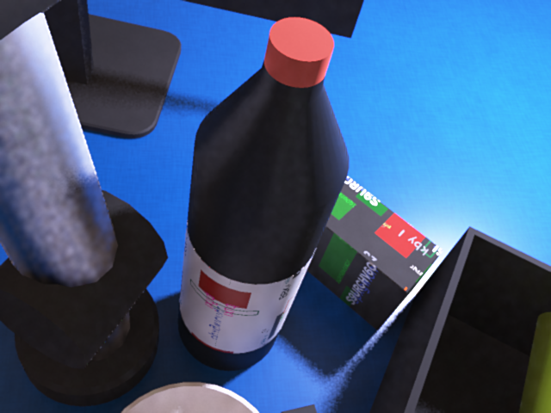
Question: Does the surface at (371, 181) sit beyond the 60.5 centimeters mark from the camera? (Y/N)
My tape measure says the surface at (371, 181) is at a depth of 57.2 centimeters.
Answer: N

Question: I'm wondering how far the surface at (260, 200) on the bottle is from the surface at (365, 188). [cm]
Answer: Approx. 30.9 centimeters

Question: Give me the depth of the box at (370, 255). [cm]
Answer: Approx. 43.9 centimeters

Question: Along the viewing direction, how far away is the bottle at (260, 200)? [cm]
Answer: Approx. 27.2 centimeters

